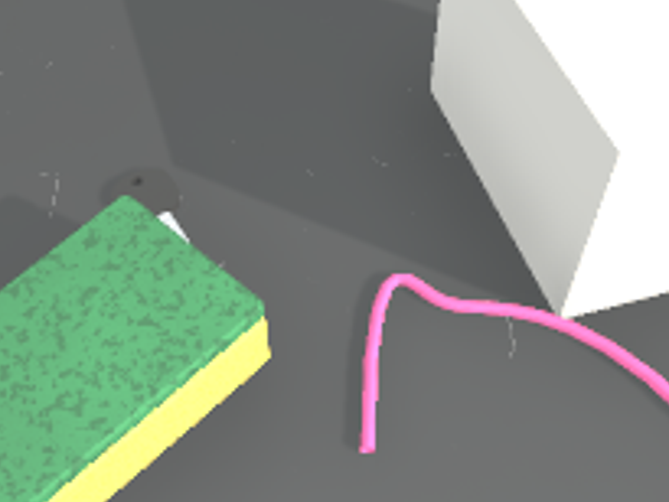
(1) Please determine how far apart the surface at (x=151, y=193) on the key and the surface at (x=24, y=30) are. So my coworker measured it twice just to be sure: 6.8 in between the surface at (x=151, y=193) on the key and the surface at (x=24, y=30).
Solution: Straight line: 6.8 in.
